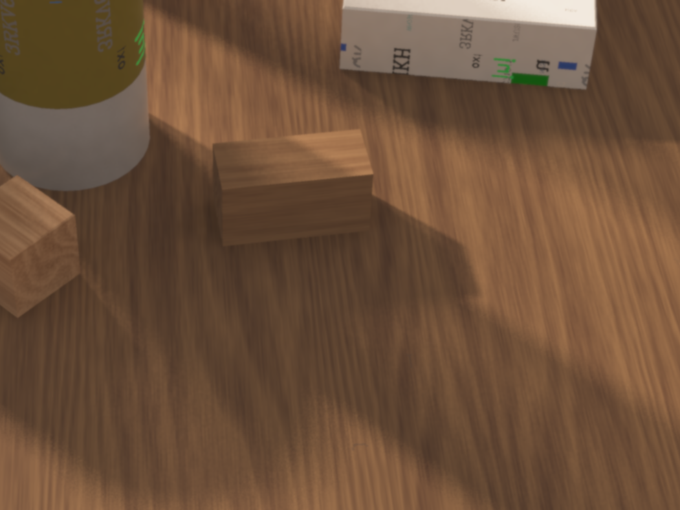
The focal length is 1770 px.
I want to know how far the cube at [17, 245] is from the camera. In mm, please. 596 millimeters
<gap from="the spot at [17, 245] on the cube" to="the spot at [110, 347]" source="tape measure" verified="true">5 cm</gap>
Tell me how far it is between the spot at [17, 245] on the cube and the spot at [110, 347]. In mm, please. 50 millimeters
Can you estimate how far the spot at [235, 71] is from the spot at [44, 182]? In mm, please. 105 millimeters
